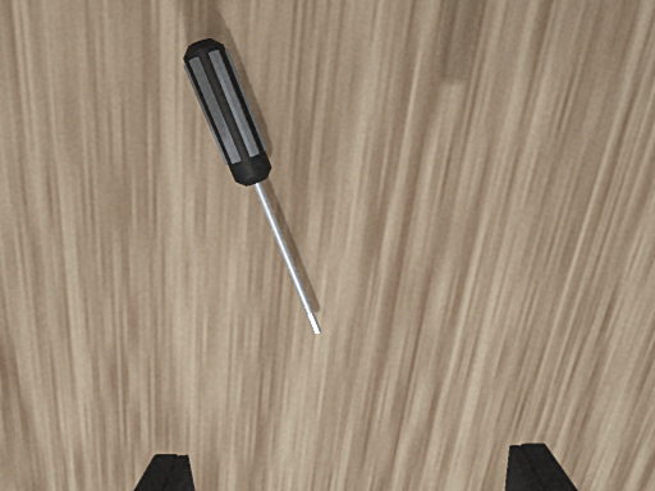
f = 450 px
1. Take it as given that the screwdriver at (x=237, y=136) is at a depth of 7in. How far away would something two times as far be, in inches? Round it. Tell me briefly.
It works out to 14in.
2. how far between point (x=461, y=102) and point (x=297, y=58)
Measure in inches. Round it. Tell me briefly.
A straight line from point (x=461, y=102) to point (x=297, y=58) would be 3in long.
